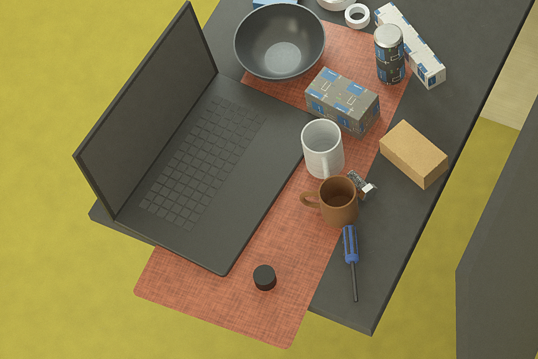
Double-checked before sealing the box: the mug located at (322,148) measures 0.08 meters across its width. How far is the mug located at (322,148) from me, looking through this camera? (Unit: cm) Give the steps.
Physical size = 8.0 cm (as stated)
Endpoints: (304, 152), (342, 144)
Size in pixels = sqrt((342 - 304)^2 + (152 - 144)^2) = 39 px
Focal length: about 1380 px
Distance = focal length * physical size / size in pixels = 1380 * 8.0 / 39 = 283.1 cm
